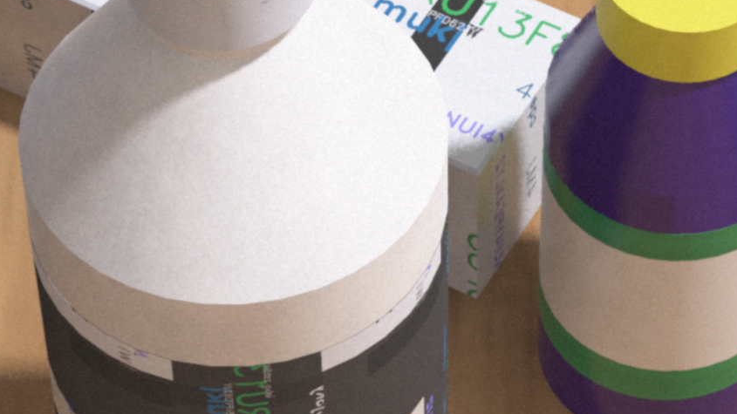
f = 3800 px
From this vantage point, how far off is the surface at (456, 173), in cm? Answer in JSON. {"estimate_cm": 70.4}
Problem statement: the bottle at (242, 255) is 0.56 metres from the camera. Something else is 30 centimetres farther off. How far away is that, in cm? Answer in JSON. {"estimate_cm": 86}
